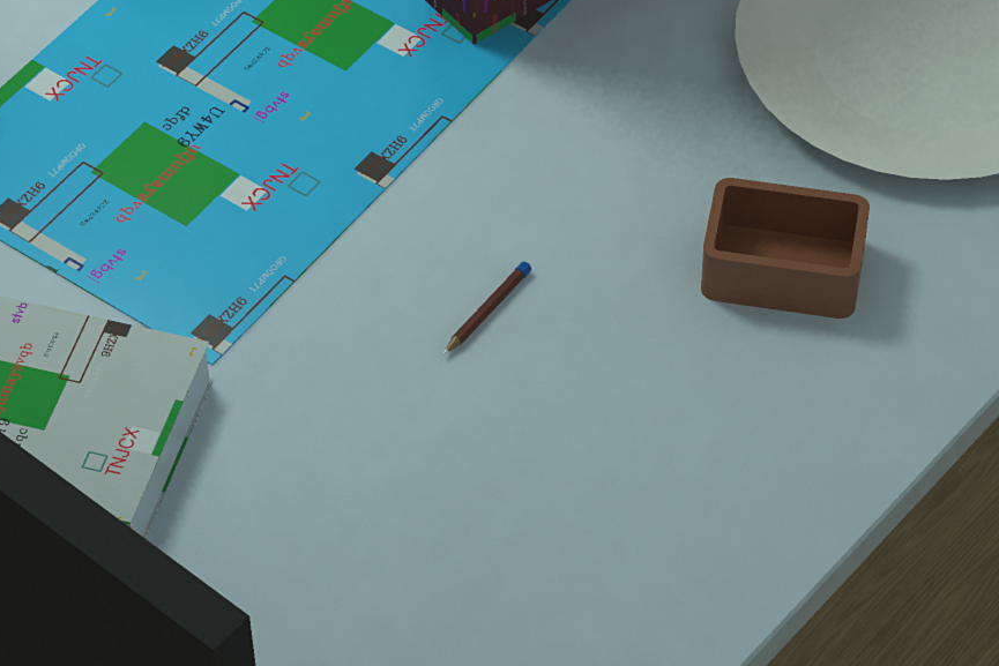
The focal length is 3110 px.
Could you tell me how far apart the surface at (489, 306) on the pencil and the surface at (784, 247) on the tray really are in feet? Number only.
0.6
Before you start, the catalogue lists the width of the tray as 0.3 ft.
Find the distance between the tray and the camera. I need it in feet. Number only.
6
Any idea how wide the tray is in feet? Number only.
0.3
